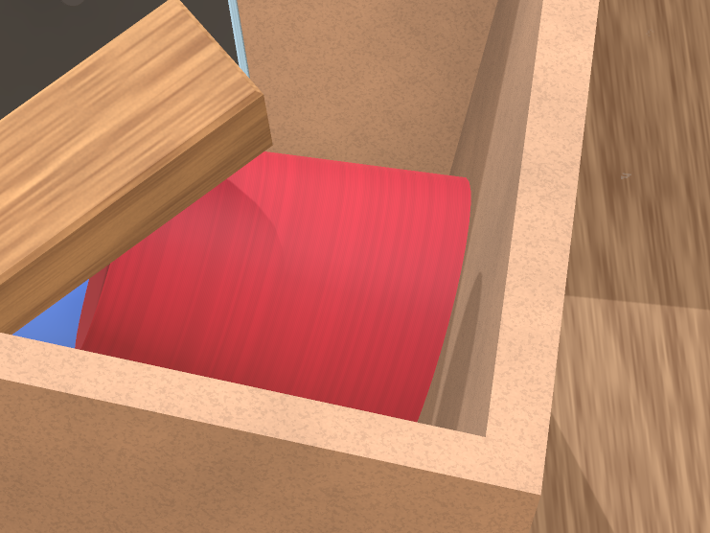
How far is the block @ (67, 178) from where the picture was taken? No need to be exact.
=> 105cm
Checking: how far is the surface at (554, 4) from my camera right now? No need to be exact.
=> 109cm
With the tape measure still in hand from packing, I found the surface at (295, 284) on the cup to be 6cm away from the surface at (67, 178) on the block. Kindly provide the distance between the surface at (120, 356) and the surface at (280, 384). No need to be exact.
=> 4cm
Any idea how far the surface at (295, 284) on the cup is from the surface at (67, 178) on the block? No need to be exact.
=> 6cm
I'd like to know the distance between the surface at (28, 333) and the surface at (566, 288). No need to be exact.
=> 25cm
